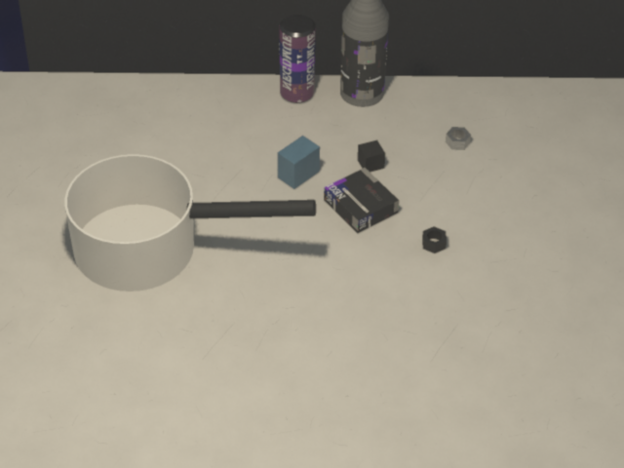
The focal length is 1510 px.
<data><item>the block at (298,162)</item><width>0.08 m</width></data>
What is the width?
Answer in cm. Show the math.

Physical size = 8.0 cm (your figure)
So the width is 8.0 cm.
